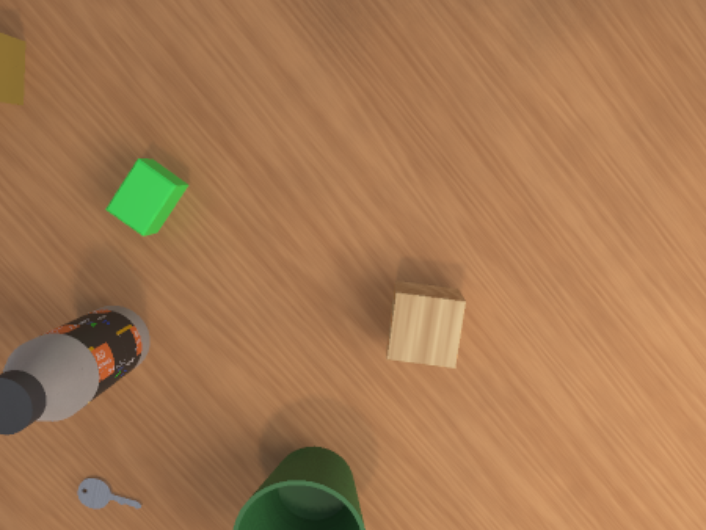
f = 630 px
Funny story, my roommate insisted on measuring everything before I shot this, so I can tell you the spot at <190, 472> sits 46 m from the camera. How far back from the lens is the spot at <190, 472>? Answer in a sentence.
Roughly 46cm. The 46 m figure must have the wrong number or unit.
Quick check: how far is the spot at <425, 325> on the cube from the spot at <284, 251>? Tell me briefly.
About 11.1cm apart.
